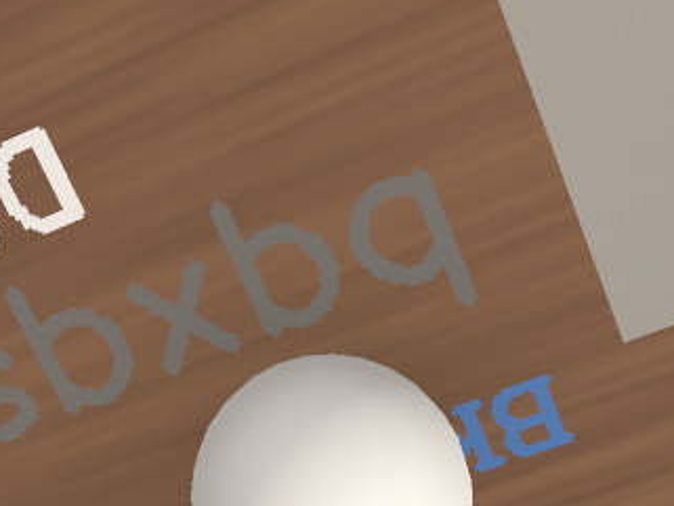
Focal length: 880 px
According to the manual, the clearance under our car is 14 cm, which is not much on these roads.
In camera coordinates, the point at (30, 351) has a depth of 15.4 cm.
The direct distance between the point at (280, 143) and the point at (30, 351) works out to 5.8 cm.
